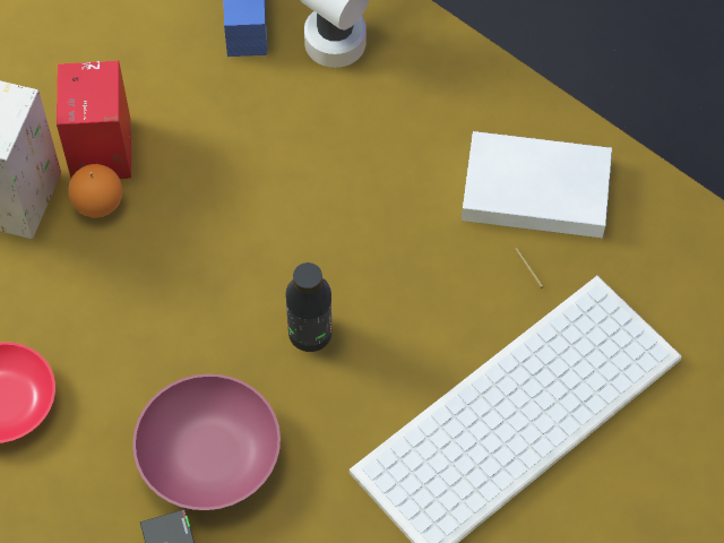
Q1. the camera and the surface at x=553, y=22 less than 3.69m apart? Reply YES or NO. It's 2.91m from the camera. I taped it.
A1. YES.

